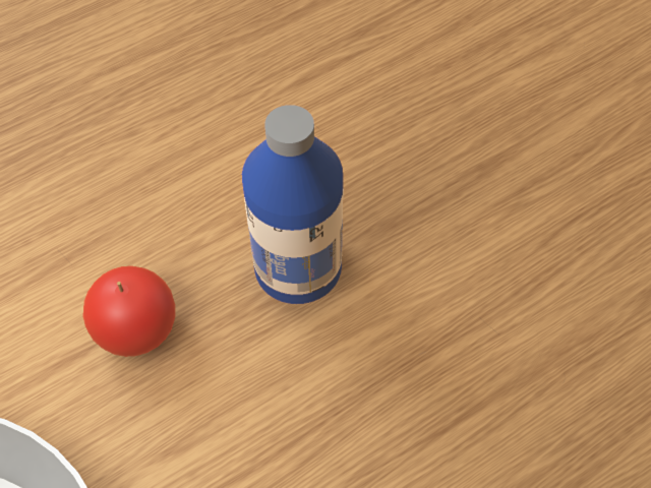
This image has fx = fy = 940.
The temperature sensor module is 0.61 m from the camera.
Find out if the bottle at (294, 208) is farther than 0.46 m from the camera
yes
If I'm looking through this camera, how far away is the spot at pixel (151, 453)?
approx. 0.637 m
